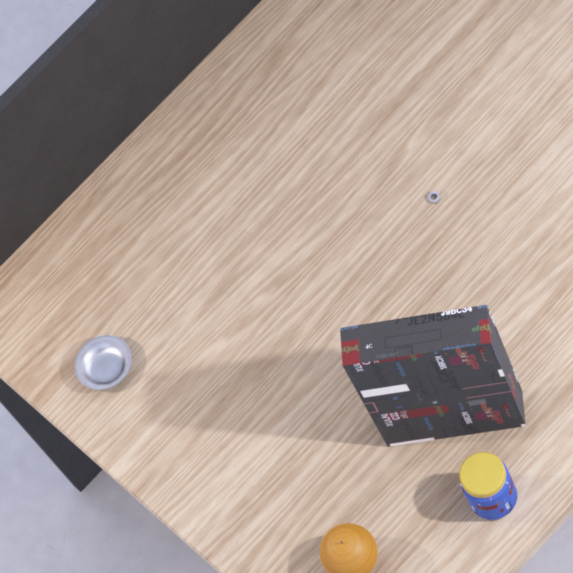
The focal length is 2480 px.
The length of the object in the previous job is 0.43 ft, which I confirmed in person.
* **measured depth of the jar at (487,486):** 11 ft
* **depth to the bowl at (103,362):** 12 ft
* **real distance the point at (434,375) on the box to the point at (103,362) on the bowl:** 2 ft
